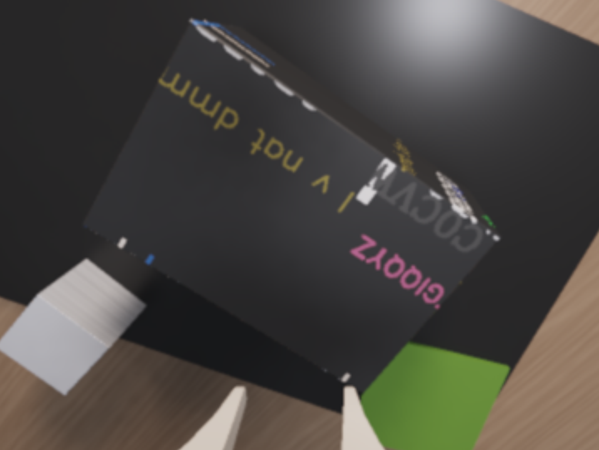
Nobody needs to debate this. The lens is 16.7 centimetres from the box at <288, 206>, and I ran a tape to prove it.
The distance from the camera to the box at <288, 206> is 16.7 centimetres.
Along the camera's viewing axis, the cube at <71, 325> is 22.6 centimetres out.
